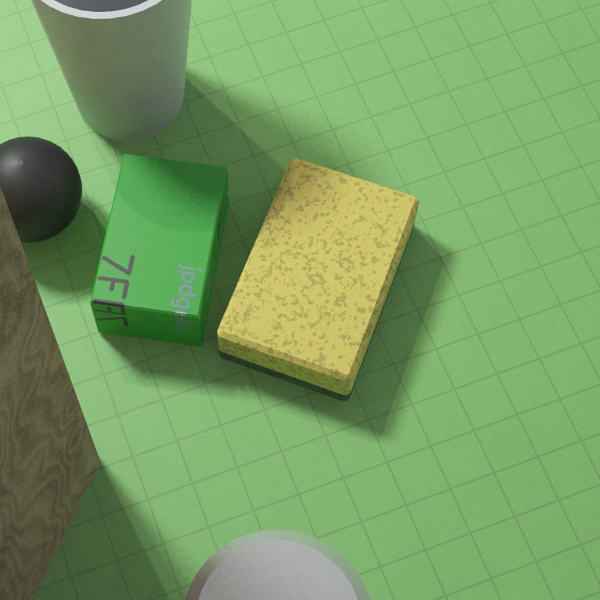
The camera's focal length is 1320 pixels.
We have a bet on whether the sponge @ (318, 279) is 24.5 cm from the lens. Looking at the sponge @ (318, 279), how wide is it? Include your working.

Depth ≈ 52.2 cm
Edge pixels: (251, 252), (385, 302)
Span in the image = √((385 - 251)² + (302 - 252)²) = 143 px
Actual span = depth × span in the image / focal length = 52.2 × 143 / 1320 = 5.7 cm
